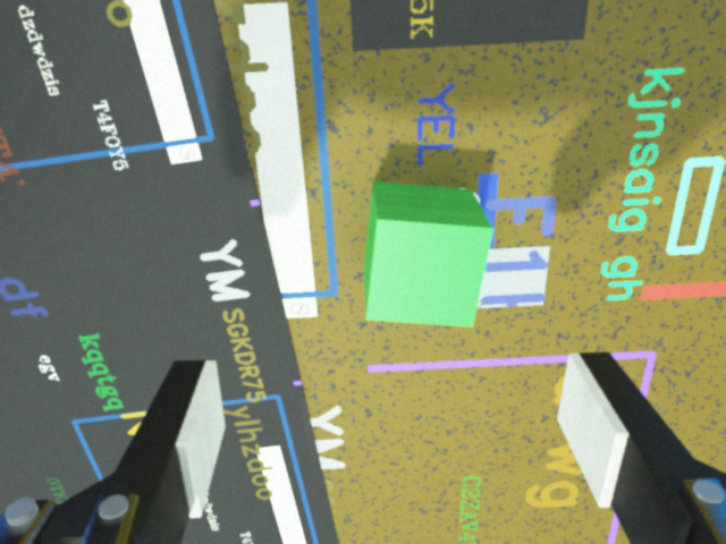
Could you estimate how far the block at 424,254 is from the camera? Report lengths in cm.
17.1
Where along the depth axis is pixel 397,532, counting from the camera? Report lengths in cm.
27.4
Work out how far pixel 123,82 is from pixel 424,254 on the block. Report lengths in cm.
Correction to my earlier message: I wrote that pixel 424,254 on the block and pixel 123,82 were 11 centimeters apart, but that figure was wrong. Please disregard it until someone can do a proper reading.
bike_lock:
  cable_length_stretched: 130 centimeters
10.5
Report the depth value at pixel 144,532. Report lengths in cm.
9.7
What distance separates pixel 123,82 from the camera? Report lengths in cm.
17.8
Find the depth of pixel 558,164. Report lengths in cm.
19.4
